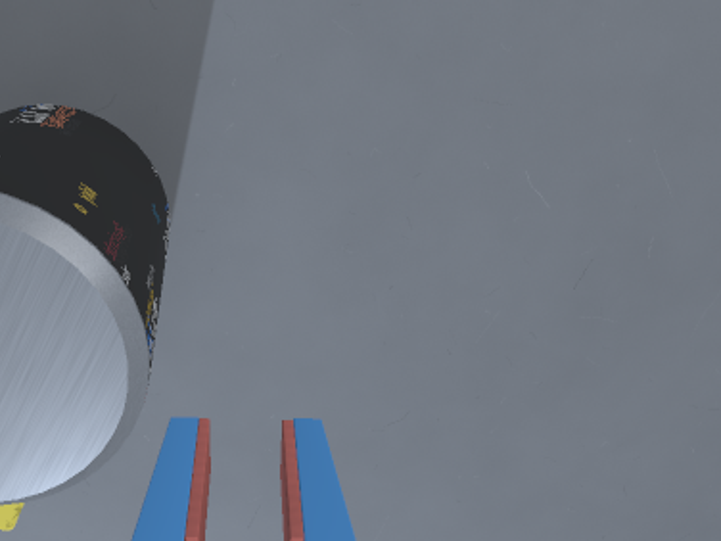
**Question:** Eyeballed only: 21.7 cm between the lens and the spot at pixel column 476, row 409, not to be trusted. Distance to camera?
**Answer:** I'd estimate 29.7 cm.

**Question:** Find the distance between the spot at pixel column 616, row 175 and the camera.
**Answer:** Roughly 27.2 cm from the viewpoint.

